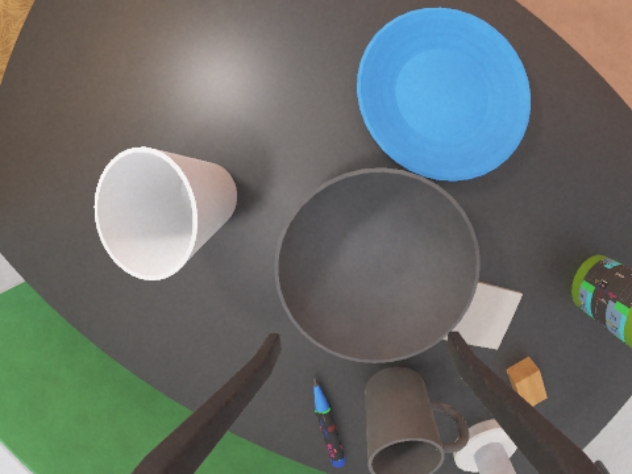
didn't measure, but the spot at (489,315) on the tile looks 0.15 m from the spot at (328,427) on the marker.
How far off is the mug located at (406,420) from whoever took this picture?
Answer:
0.242 m.
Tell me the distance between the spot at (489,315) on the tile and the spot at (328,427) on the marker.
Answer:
0.212 m.
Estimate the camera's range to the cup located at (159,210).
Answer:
0.271 m.
